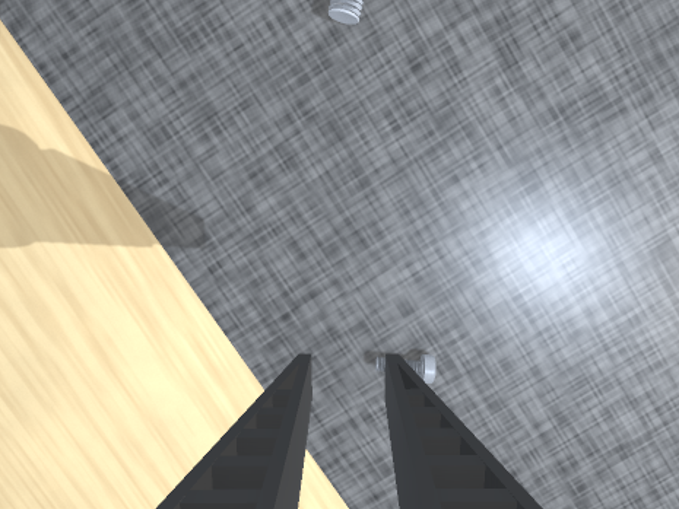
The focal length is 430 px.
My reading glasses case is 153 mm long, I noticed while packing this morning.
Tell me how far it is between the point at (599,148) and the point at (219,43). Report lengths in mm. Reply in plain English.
Measured in 3D, the distance from the point at (599,148) to the point at (219,43) is 206 mm.
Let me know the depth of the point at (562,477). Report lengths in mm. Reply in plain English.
The distance between the lens and the point at (562,477) is 255 mm.
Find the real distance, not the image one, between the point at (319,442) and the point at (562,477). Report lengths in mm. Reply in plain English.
Straight-line distance, the point at (319,442) to the point at (562,477): 146 mm.
